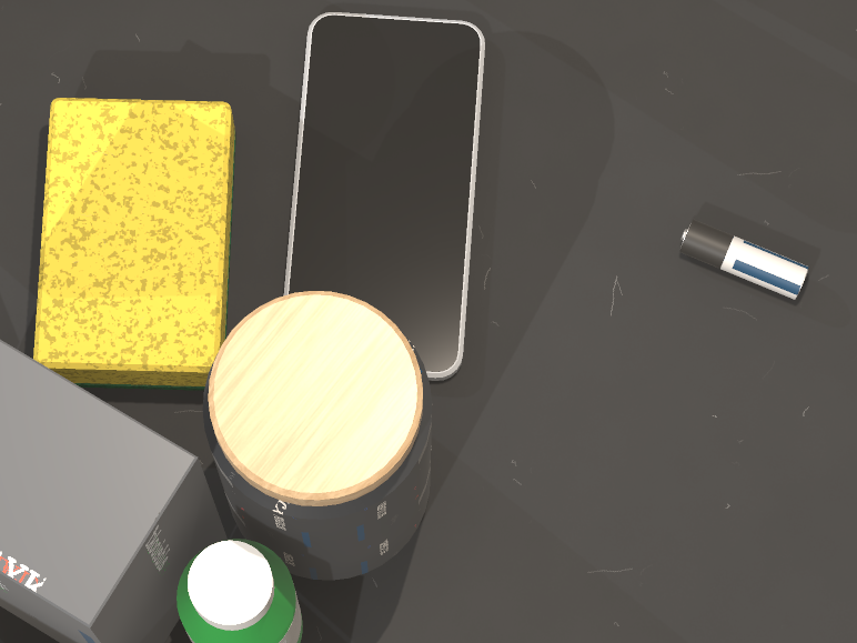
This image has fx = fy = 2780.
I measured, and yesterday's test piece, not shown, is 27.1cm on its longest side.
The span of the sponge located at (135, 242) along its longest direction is 11.4cm.
